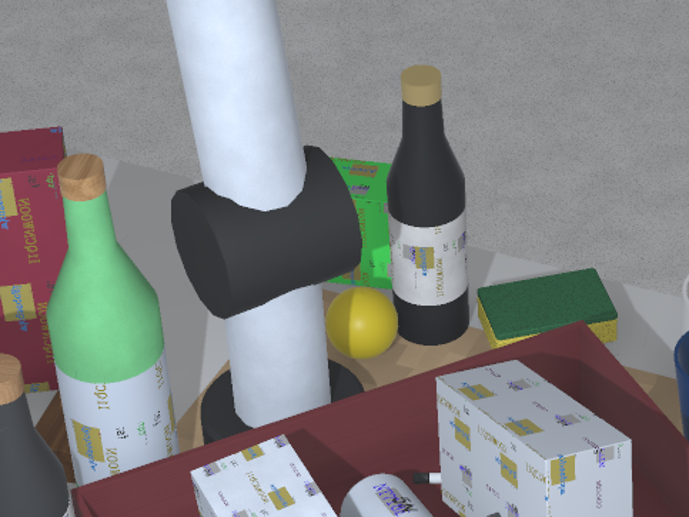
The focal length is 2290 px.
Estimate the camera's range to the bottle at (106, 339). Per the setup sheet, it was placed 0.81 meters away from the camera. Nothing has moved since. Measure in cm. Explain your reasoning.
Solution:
Distance ≈ 81.0 cm (given)
There's nothing to calculate: the depth is 81.0 cm.
